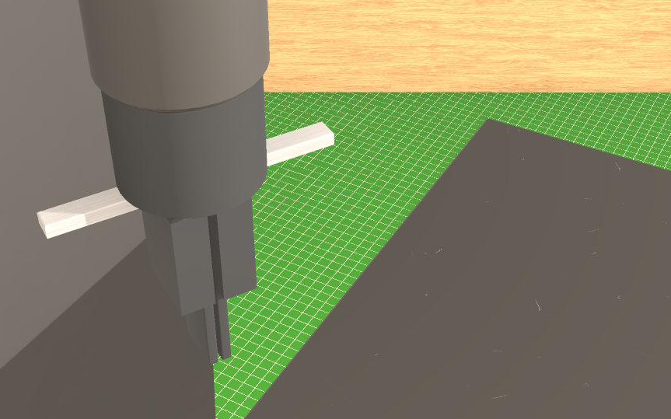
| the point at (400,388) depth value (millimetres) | 678 |
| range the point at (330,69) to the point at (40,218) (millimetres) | 2281 |
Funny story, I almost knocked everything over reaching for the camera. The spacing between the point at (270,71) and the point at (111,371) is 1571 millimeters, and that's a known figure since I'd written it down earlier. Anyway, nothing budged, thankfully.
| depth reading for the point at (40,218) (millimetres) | 365 |
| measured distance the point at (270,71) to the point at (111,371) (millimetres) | 1571 |
